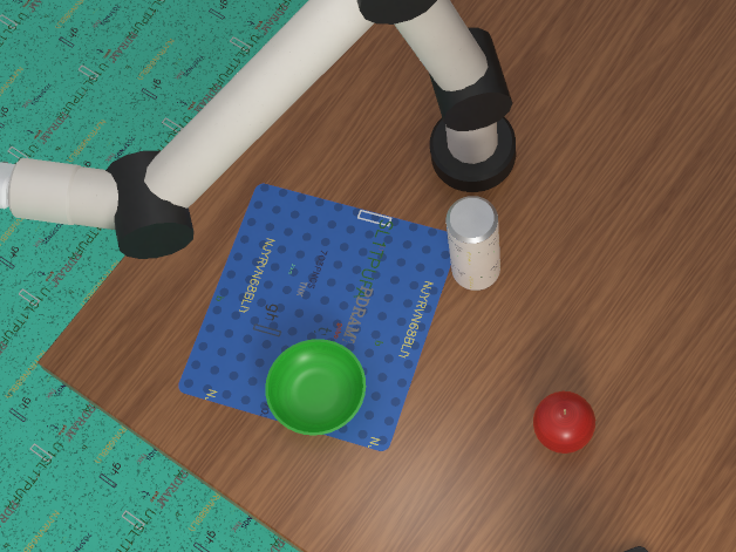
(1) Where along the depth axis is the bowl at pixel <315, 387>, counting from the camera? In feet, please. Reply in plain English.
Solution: The camera is separated from the bowl at pixel <315, 387> by 5.5 feet.
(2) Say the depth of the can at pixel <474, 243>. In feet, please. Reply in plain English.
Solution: Relative to the camera, the can at pixel <474, 243> sits at a depth of 5.2 feet.
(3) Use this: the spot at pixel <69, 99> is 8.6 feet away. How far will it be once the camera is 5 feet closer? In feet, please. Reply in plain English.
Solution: That comes to 3.6 feet.
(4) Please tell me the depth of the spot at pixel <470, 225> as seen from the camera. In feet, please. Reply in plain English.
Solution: The camera is separated from the spot at pixel <470, 225> by 5.2 feet.
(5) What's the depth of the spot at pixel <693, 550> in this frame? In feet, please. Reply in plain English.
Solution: The spot at pixel <693, 550> sits 5.2 feet from the camera.
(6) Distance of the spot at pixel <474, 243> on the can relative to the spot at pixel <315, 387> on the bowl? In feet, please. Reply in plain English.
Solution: Going straight from the spot at pixel <315, 387> on the bowl to the spot at pixel <474, 243> on the can covers 0.8 feet.
